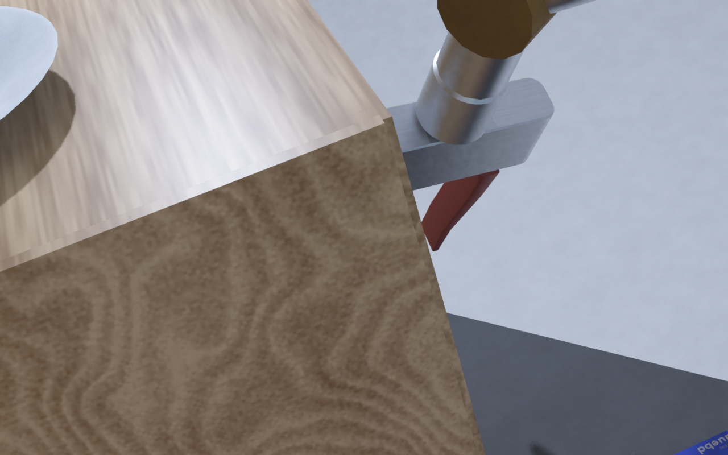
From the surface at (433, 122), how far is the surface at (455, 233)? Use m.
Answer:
1.641 metres.
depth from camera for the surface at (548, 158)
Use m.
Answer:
2.449 metres.
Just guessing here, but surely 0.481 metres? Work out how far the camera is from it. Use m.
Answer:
2.449 metres.
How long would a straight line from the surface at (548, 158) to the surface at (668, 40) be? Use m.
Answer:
0.459 metres.
